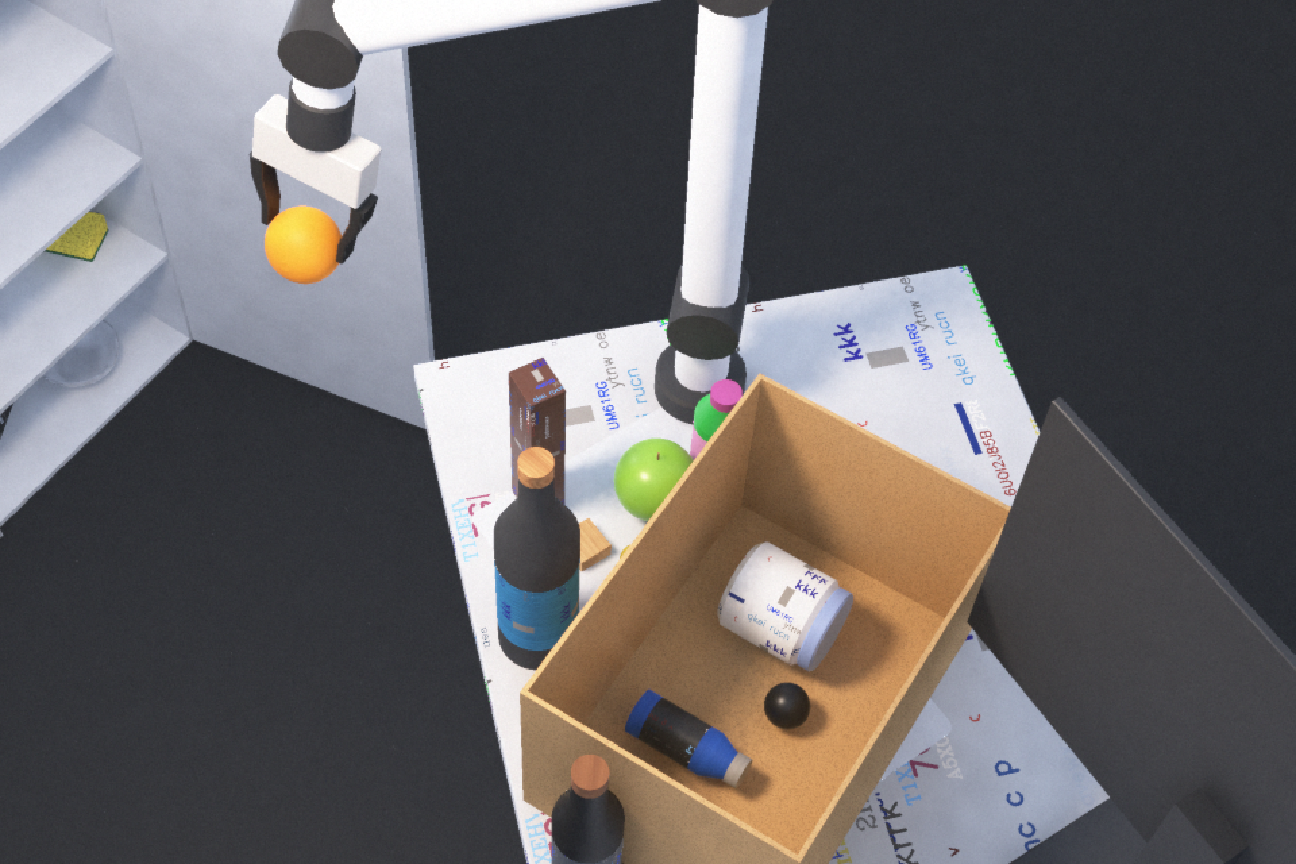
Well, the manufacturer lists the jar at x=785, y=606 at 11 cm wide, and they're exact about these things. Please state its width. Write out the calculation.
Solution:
True size ≈ 11.0 cm (your figure)
There's nothing to calculate: the width is 11.0 cm.
